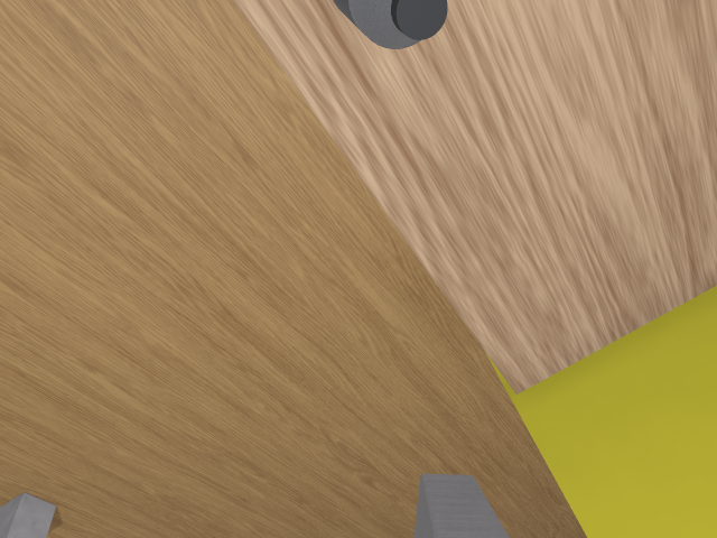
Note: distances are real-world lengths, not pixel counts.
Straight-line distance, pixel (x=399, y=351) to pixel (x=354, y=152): 134.7 cm.
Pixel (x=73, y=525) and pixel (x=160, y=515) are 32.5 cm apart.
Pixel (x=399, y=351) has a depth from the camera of 177.6 cm.
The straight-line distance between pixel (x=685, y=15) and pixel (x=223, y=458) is 192.7 cm.
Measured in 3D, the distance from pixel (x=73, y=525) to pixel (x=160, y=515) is 32.5 cm.
